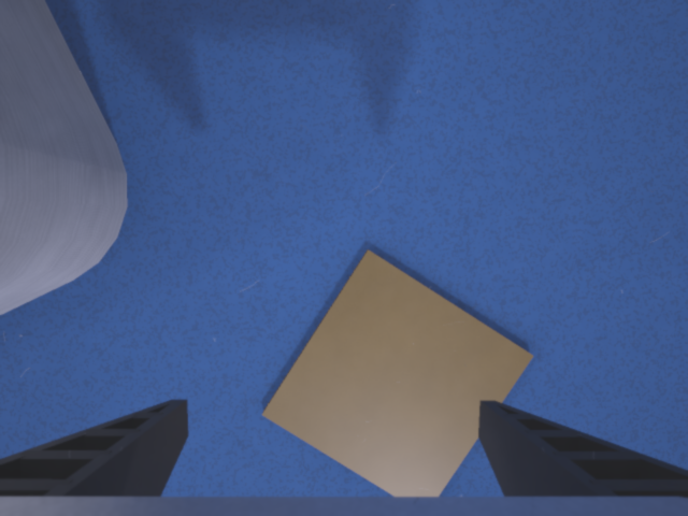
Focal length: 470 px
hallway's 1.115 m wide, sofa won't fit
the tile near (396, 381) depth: 0.239 m.
